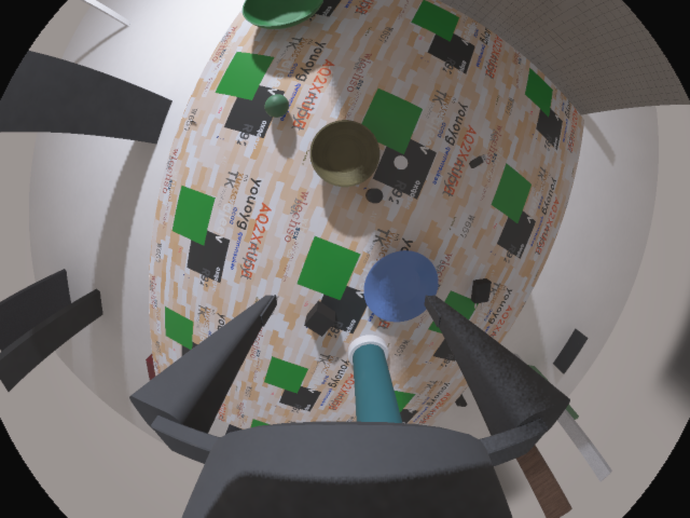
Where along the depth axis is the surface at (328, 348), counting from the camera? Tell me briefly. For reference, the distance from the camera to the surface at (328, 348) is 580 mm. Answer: The distance between the lens and the surface at (328, 348) is 580 mm.
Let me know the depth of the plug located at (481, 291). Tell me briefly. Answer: The plug located at (481, 291) sits 515 mm from the camera.
